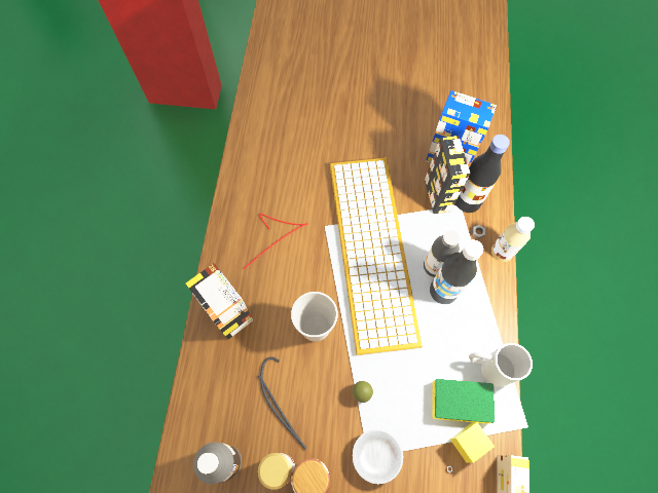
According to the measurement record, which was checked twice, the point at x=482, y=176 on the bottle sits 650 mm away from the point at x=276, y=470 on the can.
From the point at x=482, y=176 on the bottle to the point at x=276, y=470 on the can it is 650 mm.
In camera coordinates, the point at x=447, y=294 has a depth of 991 mm.
